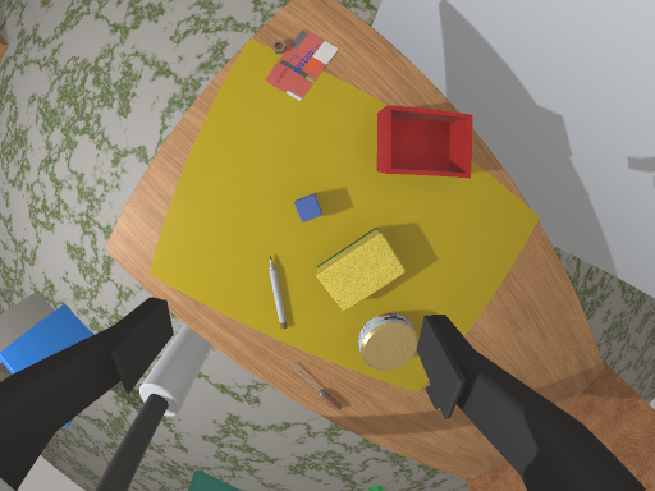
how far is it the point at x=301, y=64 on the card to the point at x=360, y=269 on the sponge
26.7 cm
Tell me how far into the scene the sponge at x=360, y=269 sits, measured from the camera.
36.2 cm
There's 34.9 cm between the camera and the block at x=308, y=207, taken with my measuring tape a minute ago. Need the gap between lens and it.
34.9 cm
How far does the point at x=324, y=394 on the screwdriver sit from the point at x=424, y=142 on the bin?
41.3 cm
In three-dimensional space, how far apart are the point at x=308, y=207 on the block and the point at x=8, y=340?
159.5 cm
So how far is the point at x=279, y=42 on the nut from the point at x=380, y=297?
36.9 cm
